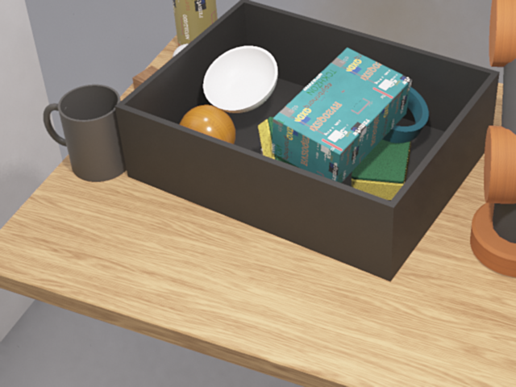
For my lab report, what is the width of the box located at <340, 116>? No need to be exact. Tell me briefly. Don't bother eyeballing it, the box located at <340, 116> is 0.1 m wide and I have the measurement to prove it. The stated value is 0.1 m.
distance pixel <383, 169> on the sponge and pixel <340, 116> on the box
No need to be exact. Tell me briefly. 0.1 m
